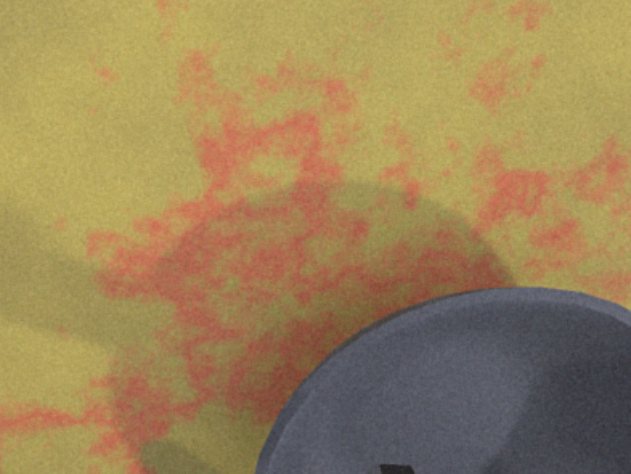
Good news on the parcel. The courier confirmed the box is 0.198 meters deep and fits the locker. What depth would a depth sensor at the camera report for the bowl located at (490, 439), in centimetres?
Approximately 18.1 centimeters.

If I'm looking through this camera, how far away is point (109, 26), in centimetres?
Close to 10.9 centimeters.

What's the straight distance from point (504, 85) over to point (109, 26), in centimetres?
roughly 9.5 centimeters

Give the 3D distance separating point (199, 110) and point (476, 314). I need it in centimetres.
Looks like 8.9 centimeters.

